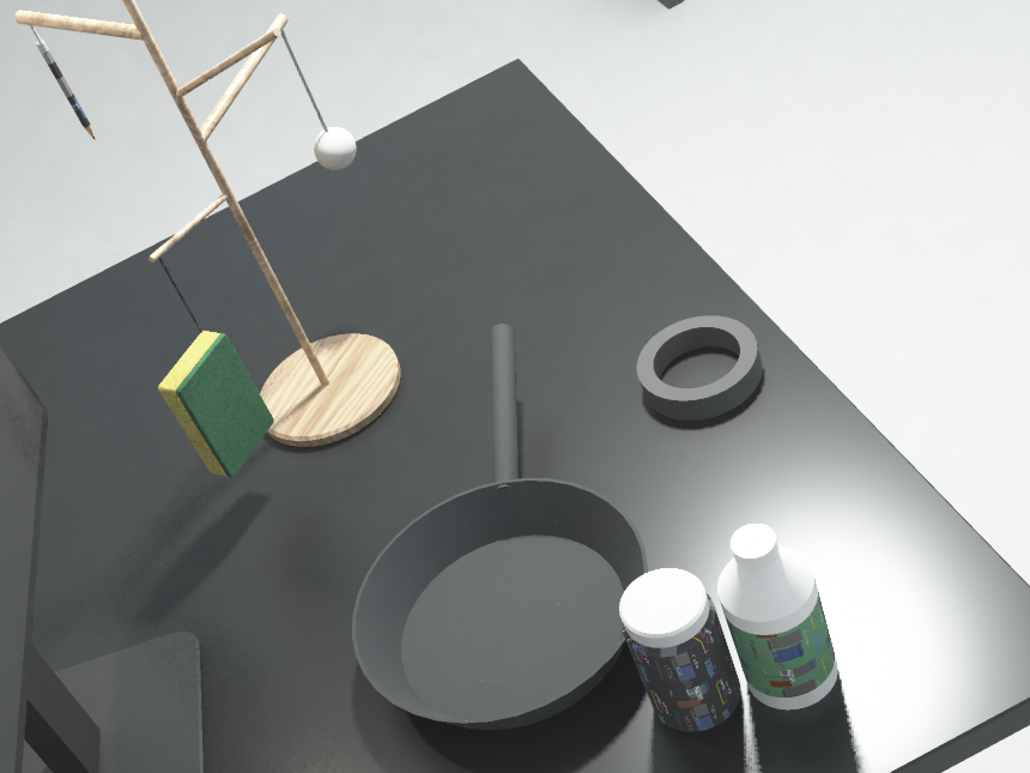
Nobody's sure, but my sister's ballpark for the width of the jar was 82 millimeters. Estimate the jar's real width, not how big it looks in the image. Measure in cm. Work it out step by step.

Depth ≈ 110.4 cm
Edges: (636, 664), (723, 635)
Apparent size = √((723 − 636)² + (664 − 635)²) = 92 px
Focal length ≈ 1610 px
Physical size = depth × apparent size ÷ focal length = 110.4 × 92 ÷ 1610 = 6.3 cm
